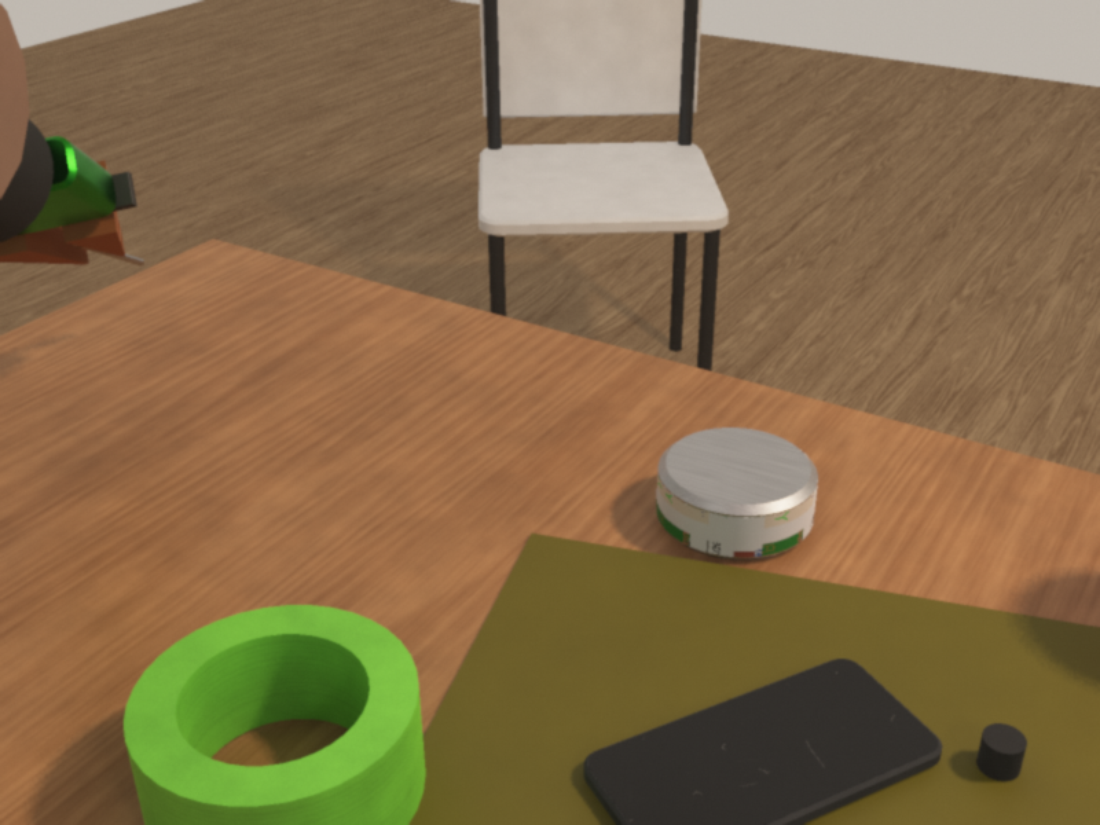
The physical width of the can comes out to 82 millimetres.
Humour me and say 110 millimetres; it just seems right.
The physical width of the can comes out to 82 millimetres.
